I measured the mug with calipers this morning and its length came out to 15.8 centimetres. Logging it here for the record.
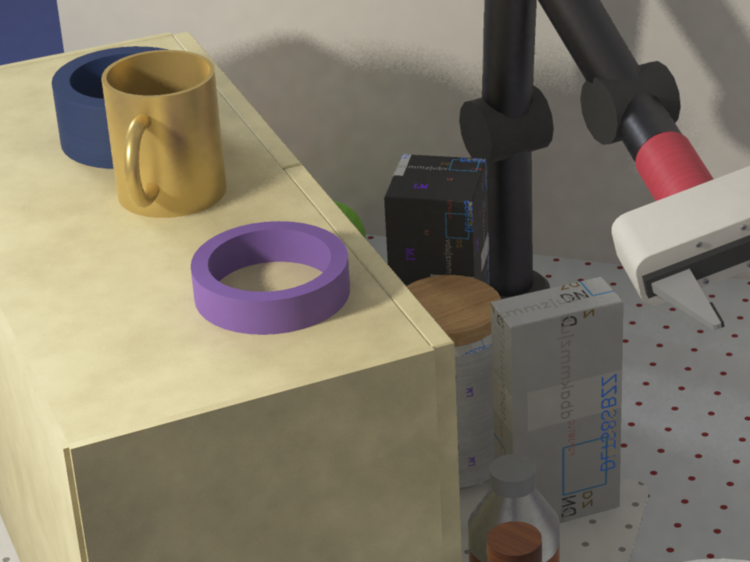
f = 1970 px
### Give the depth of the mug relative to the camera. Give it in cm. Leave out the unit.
176.2

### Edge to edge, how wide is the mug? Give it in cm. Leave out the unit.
9.9

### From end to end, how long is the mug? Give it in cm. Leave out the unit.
15.8

